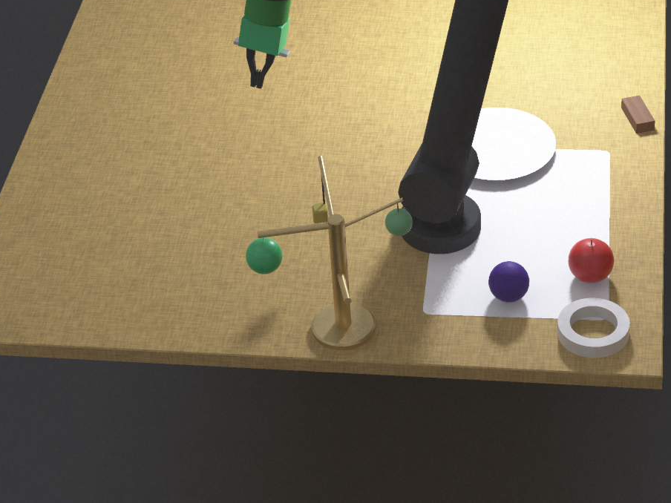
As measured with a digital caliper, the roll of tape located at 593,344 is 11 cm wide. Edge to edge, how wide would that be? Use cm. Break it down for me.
Actual size = 11.0 cm, as given
Answer: 11.0 cm
